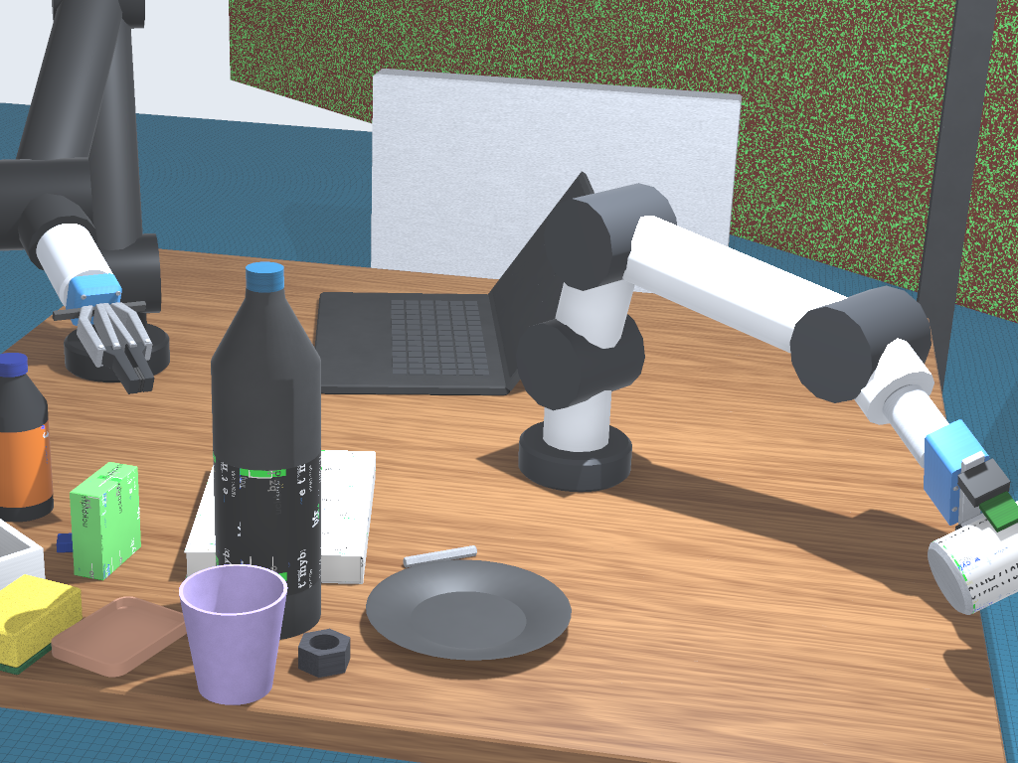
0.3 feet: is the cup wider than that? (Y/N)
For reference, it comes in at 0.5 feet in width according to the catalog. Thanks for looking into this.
Y

